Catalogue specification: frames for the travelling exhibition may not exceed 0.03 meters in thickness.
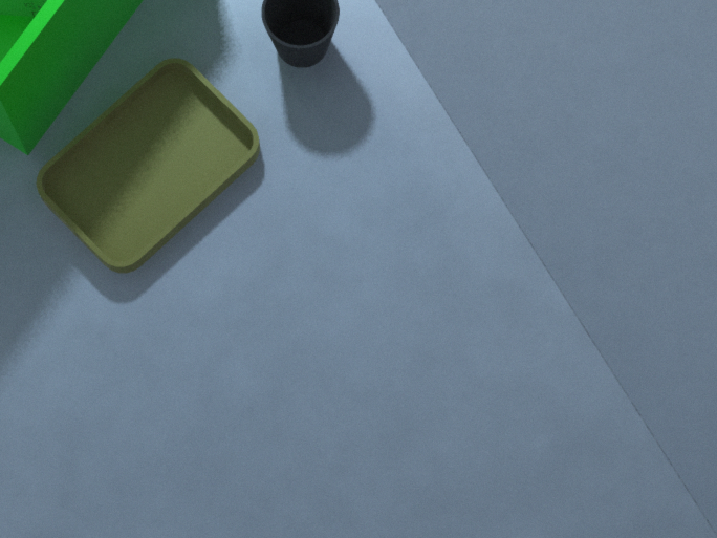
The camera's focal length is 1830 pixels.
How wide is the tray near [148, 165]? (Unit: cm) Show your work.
Depth ≈ 173.9 cm
Opposite edges: (102, 113), (195, 215)
Size in pixels = √((195 − 102)² + (215 − 113)²) = 138 px
True size = depth × size in pixels / focal length = 173.9 × 138 / 1830 = 13.1 cm
